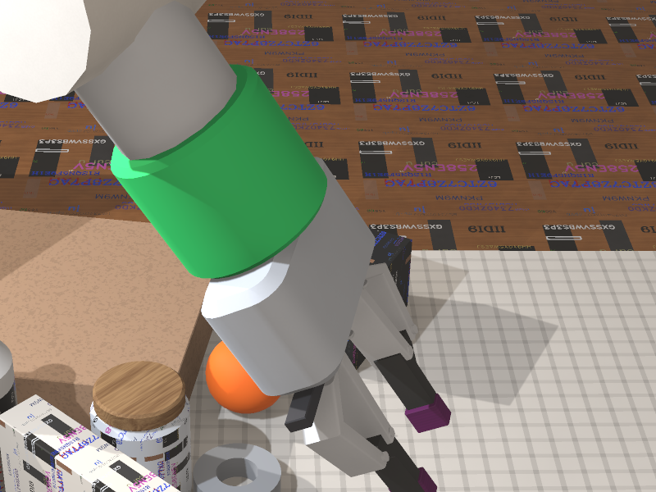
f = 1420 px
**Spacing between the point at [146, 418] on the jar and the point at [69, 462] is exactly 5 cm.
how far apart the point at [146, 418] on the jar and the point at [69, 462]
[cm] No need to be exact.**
5

